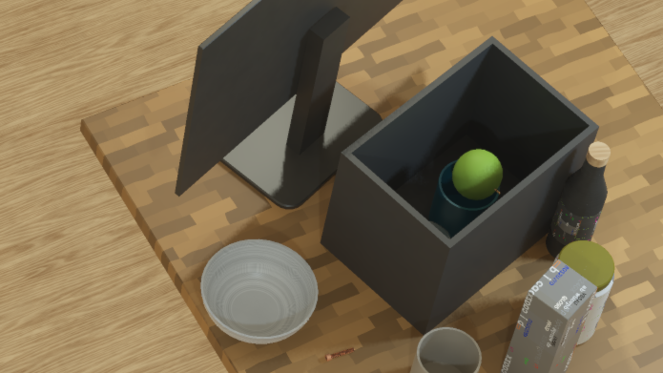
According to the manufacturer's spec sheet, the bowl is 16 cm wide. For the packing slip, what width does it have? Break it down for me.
Real span = 16.0 cm (as stated)
So the width is 16.0 cm.
